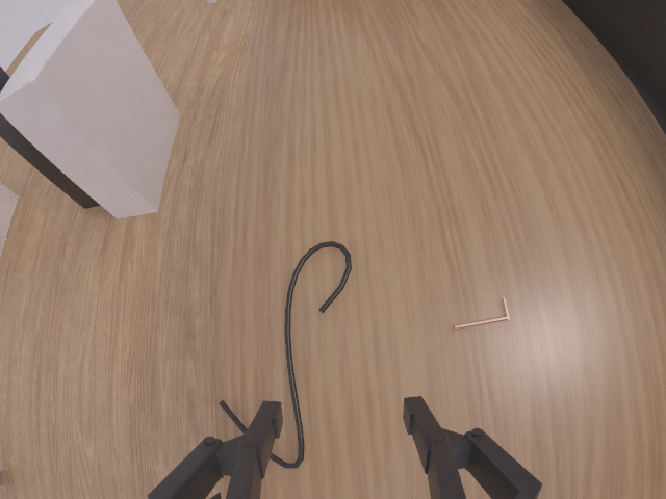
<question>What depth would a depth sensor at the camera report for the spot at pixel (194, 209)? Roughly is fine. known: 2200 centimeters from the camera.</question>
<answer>I think there's been a mix-up: it looks like 143 centimeters, not 2200 centimeters.</answer>
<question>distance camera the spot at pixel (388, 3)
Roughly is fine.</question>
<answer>It's 53 centimeters away.</answer>
